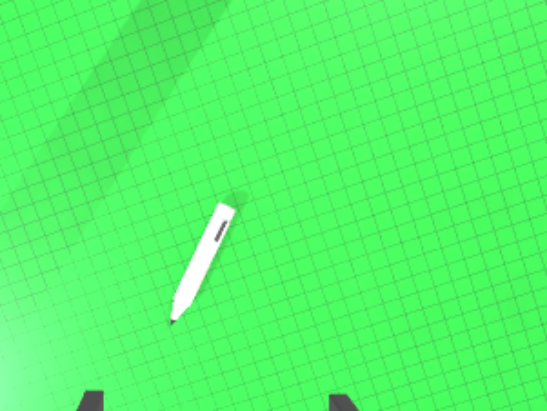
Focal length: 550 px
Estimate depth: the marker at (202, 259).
42.6 cm from the camera.
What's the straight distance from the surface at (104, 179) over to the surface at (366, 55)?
Just about 22.4 cm.
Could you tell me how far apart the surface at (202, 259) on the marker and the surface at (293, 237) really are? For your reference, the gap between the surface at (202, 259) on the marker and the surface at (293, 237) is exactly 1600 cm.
1600 cm can't be right. It looks like about 7.5 cm.
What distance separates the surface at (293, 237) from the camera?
44.9 cm from the camera.
